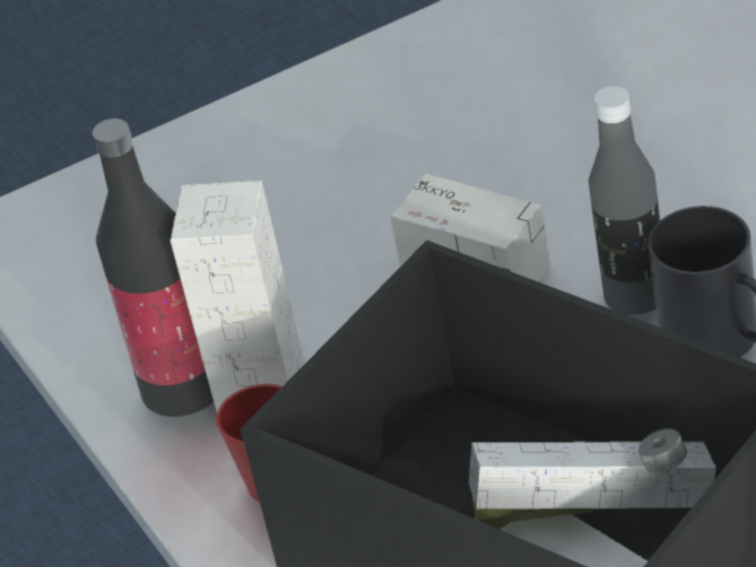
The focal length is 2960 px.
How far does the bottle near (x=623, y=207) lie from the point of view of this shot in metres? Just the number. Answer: 2.62
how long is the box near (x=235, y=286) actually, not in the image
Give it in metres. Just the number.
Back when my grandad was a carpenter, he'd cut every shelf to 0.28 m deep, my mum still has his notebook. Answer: 0.19
